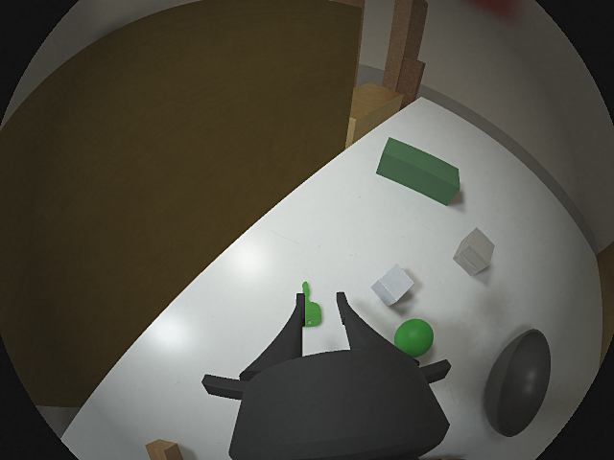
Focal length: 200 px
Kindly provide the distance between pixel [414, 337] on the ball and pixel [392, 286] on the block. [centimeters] Looks like 5.3 centimeters.
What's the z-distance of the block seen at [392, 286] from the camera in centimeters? The depth is 17.1 centimeters.
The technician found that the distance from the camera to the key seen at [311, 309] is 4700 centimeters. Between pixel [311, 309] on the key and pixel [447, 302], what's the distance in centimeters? About 15.9 centimeters, straight-line.
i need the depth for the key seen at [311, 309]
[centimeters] I think there's been a mix-up: it looks like 18.5 centimeters, not 4700 centimeters.
